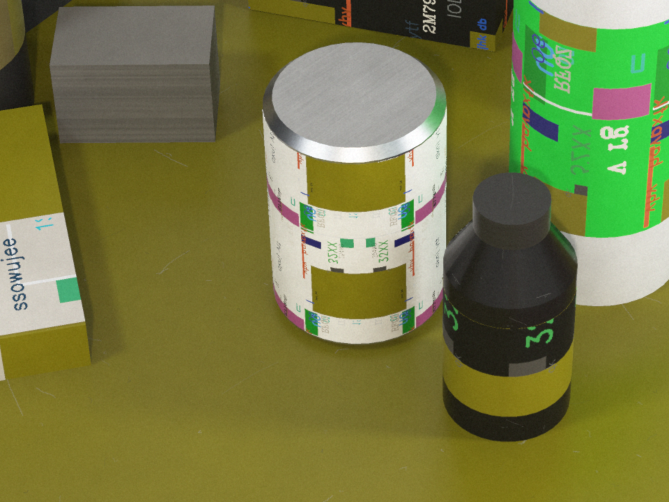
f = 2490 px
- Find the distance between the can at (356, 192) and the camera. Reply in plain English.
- About 98.3 cm.
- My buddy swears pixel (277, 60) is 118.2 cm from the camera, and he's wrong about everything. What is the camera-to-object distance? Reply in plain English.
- The depth is 118.8 cm.
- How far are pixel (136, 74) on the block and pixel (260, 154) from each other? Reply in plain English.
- Straight line: 6.8 cm.
